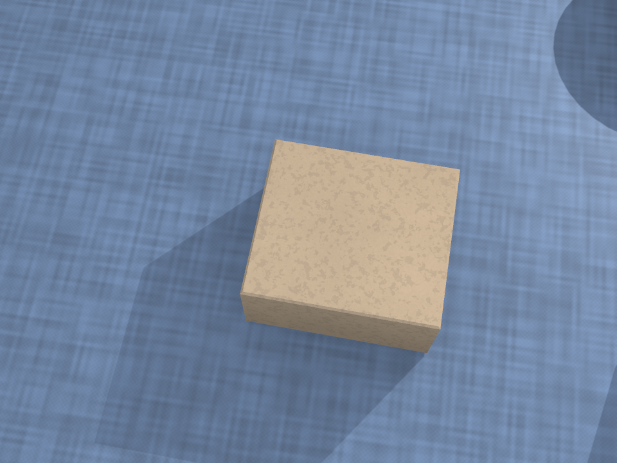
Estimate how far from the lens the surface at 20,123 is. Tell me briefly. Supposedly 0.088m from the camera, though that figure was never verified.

Relative to the camera, the surface at 20,123 sits at a depth of 0.34m.

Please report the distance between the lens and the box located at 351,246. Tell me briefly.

Relative to the camera, the box located at 351,246 sits at a depth of 0.283m.

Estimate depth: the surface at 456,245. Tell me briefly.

The camera sees the surface at 456,245 at a depth of 0.32m.

